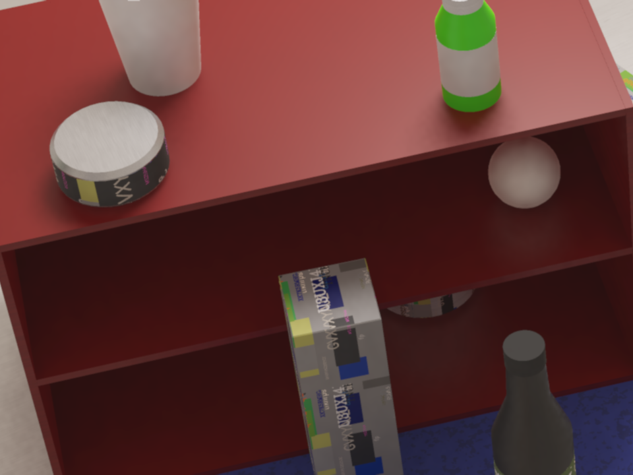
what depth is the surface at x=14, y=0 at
around 4.02 meters
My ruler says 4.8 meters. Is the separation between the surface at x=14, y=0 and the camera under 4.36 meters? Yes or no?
no
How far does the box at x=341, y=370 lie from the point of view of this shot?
around 2.43 meters
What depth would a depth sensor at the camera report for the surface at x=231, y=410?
around 2.67 meters
